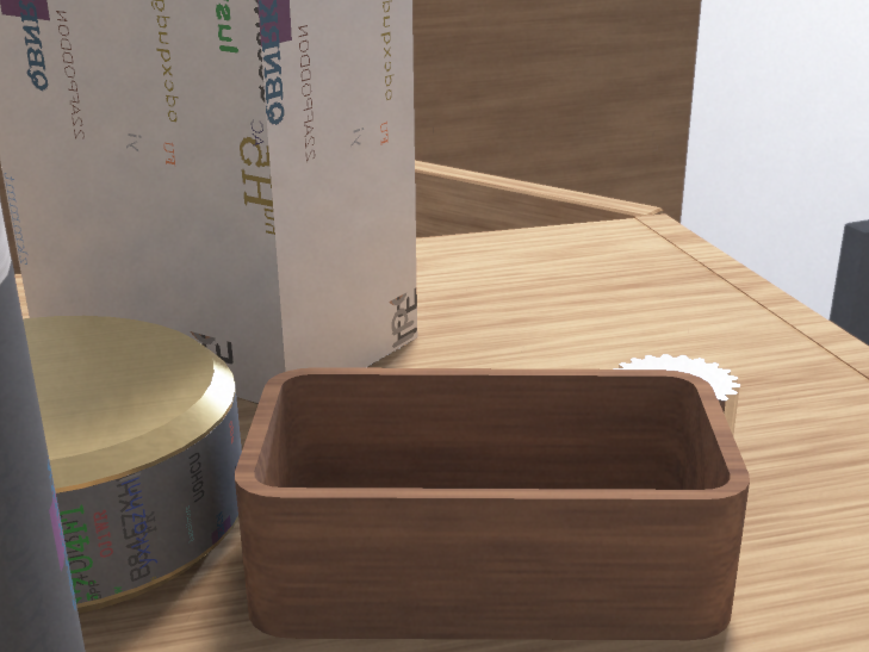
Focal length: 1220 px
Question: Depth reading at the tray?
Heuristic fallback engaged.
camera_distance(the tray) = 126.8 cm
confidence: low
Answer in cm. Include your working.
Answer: Real size ≈ 9.5 cm
Opposite edges: (237, 502), (745, 505)
Size in the image = sqrt((745 - 237)^2 + (505 - 502)^2) = 508 px
Depth = focal length * real size / size in the image = 1220 * 9.5 / 508 = 22.8 cm
